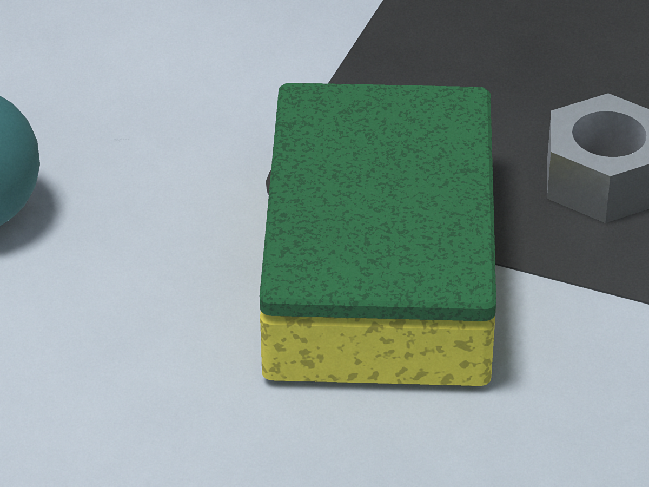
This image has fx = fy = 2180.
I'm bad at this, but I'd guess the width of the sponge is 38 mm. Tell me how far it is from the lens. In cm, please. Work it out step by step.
Real span ≈ 5.8 cm
Opposite edges: (266, 231), (494, 236)
Apparent span = √((494 - 266)² + (236 - 231)²) = 228 px
Distance from the camera = focal length · real span / apparent span = 2180 · 5.8 / 228 = 55.5 cm
